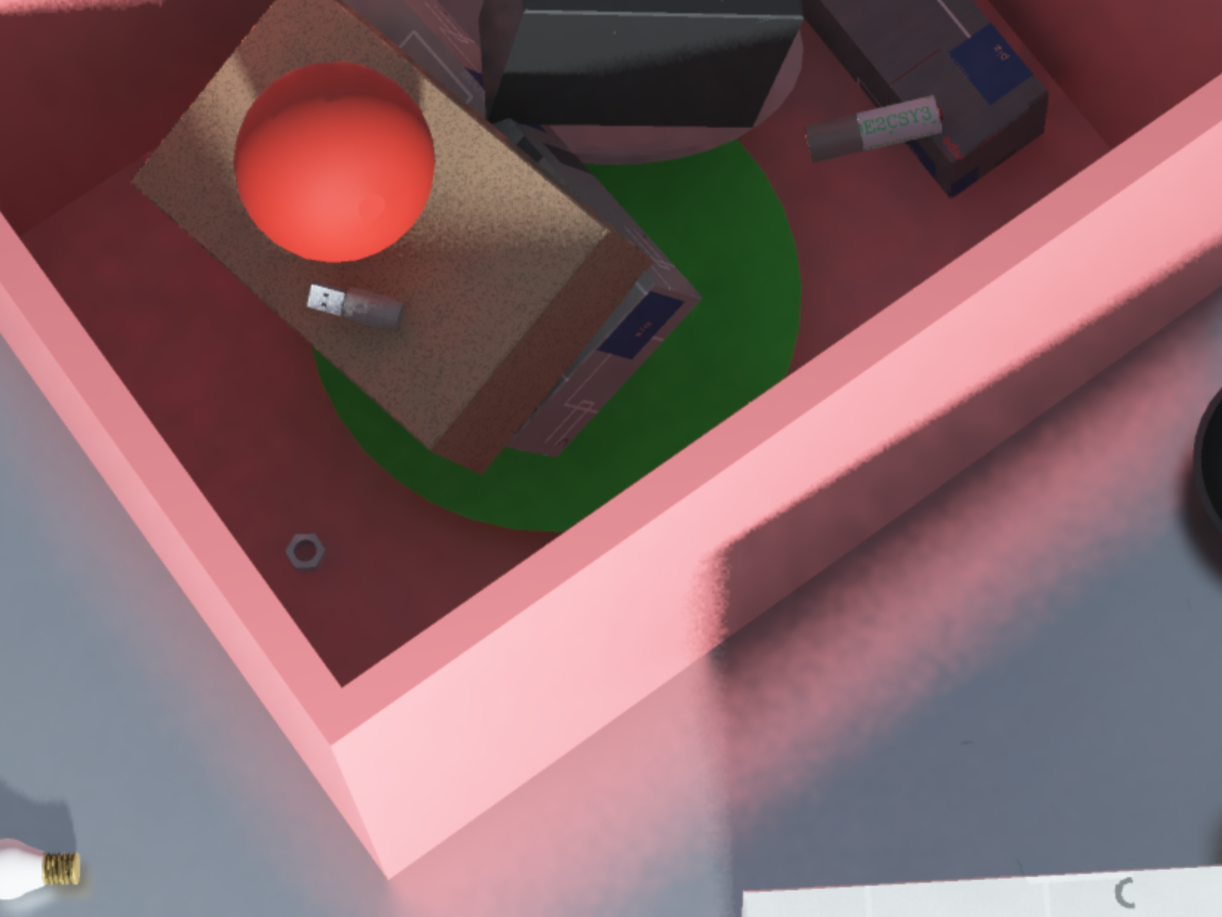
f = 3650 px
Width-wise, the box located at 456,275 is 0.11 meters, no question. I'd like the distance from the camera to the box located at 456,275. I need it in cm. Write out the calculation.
Physical size ≈ 11.0 cm (from the question)
Opposite edges: (298, 332), (479, 115)
Apparent size = sqrt((479 - 298)^2 + (332 - 115)^2) = 283 px
Distance = focal length * physical size / apparent size = 3650 * 11.0 / 283 = 141.9 cm
